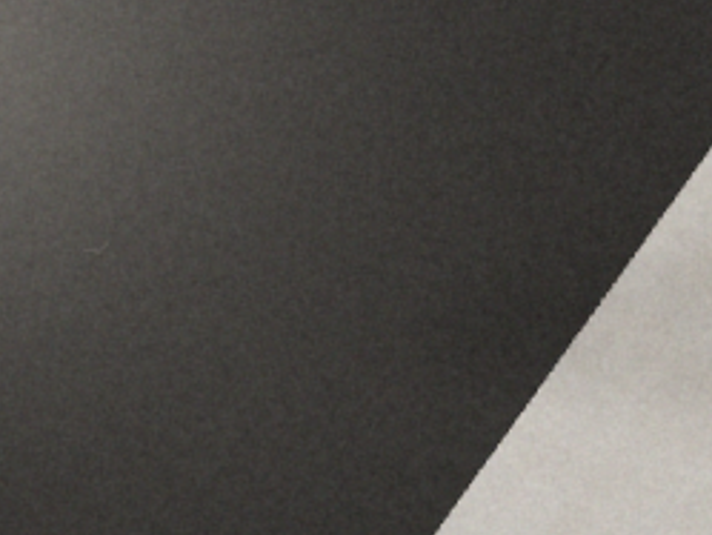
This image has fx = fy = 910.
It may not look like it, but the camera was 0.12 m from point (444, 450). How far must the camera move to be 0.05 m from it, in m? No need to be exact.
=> 0.07 m
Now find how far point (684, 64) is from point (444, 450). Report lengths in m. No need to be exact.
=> approx. 0.06 m
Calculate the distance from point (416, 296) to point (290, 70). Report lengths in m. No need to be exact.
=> approx. 0.03 m
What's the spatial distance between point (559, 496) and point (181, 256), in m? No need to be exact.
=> approx. 0.06 m
